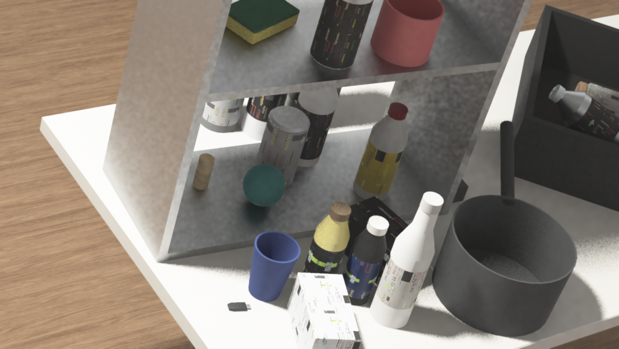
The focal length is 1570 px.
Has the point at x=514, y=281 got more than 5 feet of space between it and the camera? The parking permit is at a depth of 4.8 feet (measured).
yes
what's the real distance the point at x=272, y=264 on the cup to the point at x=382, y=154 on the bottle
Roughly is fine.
The distance is about 1 foot.
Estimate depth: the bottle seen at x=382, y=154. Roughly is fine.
That's 8 feet.
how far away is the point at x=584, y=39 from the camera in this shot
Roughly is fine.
The depth is 10 feet.
